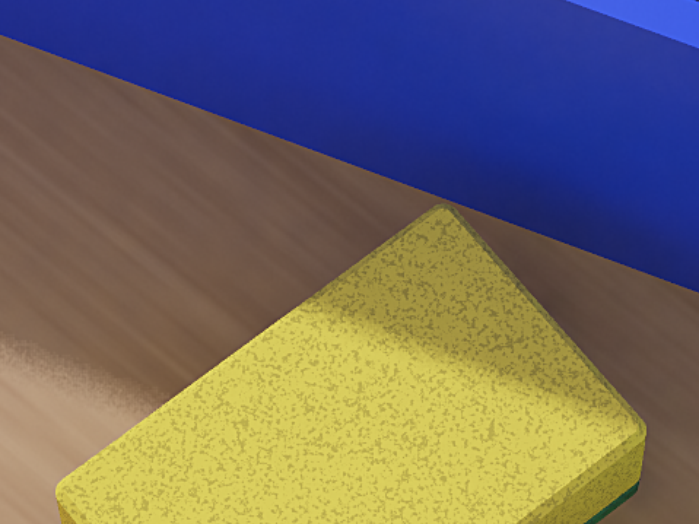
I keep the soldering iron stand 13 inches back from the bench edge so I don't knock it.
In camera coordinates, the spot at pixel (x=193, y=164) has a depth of 40 inches.
